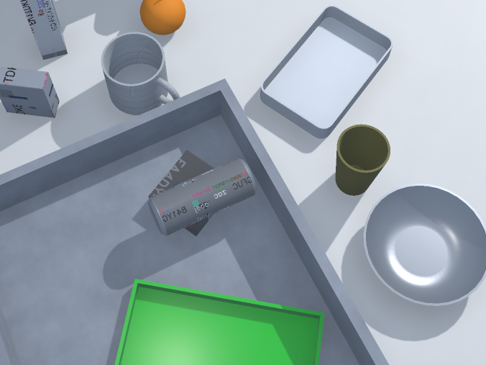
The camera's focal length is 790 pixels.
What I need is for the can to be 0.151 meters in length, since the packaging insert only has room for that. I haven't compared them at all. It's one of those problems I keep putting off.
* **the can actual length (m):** 0.136
